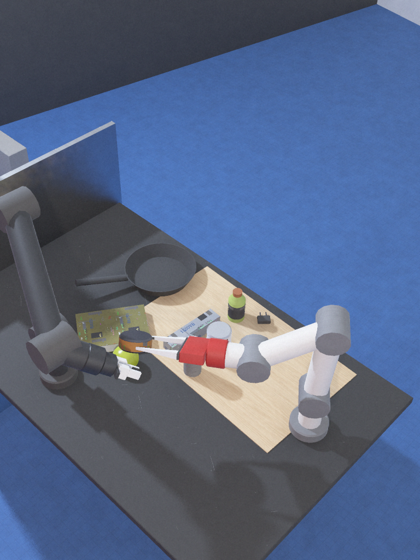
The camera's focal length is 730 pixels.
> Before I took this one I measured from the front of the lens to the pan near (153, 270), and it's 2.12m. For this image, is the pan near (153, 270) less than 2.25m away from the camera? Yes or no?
yes
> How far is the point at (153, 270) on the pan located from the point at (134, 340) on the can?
0.58m
